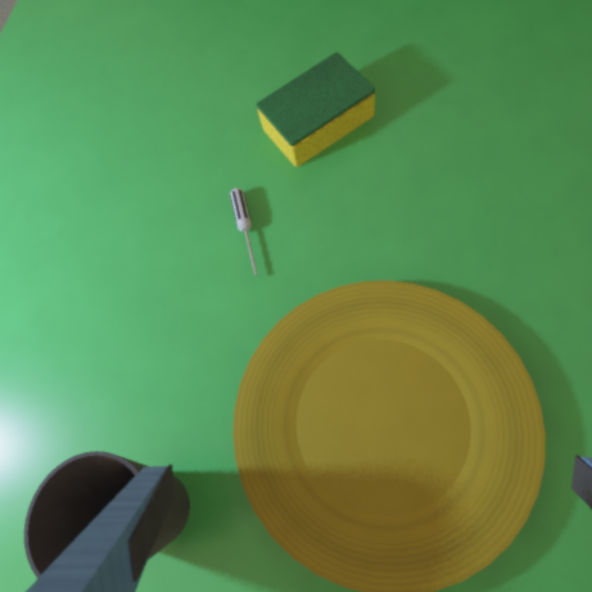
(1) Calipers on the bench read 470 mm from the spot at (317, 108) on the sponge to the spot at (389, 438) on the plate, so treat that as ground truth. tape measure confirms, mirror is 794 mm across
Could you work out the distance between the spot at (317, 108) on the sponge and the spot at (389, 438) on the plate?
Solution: It's 470 mm, as stated.
